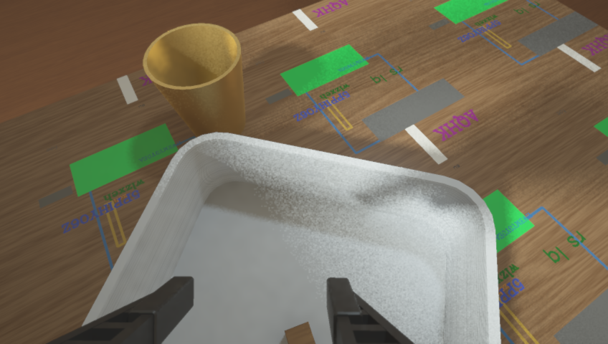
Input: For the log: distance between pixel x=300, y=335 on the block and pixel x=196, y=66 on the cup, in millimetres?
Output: About 251 millimetres
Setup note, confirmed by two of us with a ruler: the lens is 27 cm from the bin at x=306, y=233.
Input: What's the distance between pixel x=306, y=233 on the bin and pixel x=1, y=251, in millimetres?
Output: About 259 millimetres
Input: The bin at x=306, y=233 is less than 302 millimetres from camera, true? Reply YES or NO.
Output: YES
